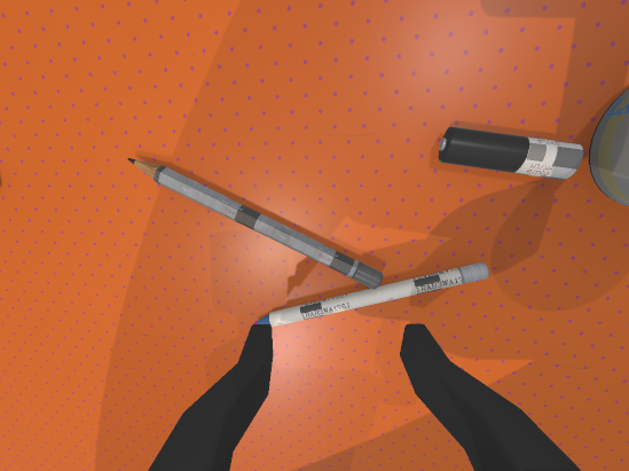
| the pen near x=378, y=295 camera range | 0.15 metres. |
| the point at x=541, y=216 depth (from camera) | 0.14 metres. |
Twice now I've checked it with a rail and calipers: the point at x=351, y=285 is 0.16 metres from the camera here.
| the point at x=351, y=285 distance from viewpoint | 0.16 metres. |
